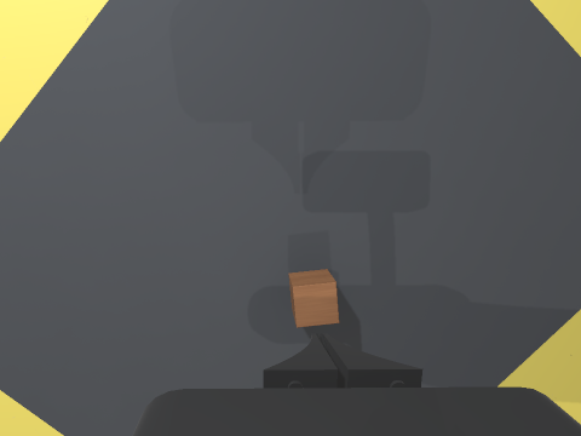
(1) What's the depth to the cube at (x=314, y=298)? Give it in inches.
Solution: 7.9 inches
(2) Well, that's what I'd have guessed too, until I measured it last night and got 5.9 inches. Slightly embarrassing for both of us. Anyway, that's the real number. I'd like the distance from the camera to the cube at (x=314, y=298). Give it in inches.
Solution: 5.9 inches
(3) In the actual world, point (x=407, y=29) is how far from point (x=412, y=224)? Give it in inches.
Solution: 3.6 inches
